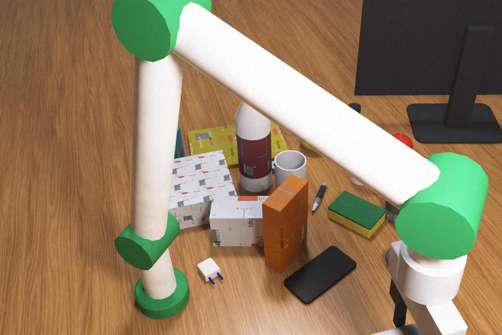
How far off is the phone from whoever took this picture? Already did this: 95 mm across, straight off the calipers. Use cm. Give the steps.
Real span ≈ 9.5 cm (your figure)
Endpoints: (309, 260), (330, 287)
Apparent span = √((330 - 309)² + (287 - 260)²) = 34 px
Focal length ≈ 520 px
Distance from the camera = focal length · real span / apparent span = 520 · 9.5 / 34 = 145.3 cm
